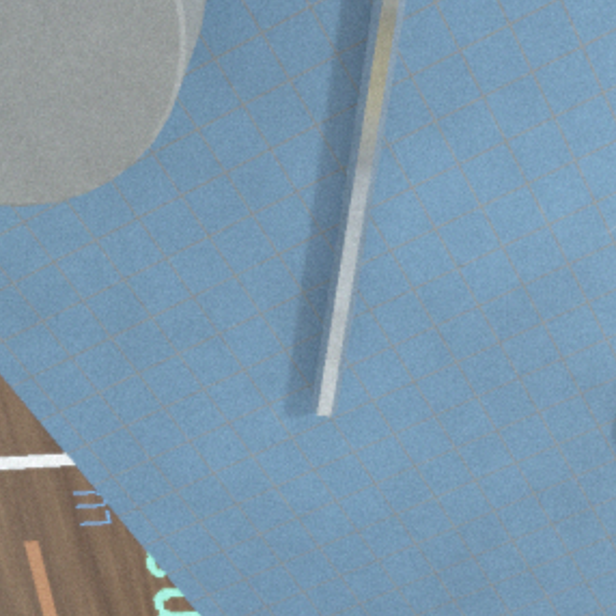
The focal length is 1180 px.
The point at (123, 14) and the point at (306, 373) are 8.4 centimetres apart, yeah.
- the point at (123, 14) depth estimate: 15.9 centimetres
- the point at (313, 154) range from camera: 19.9 centimetres
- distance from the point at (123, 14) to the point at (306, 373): 8.4 centimetres
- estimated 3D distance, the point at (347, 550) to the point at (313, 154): 8.7 centimetres
